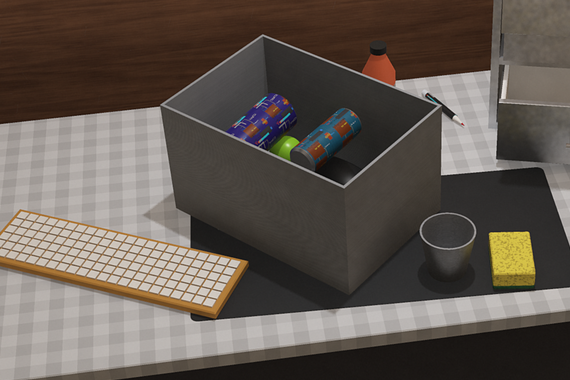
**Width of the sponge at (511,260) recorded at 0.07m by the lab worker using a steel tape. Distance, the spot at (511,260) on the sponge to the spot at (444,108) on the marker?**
0.47m

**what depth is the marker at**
2.46m

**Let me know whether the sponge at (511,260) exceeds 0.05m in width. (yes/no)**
yes

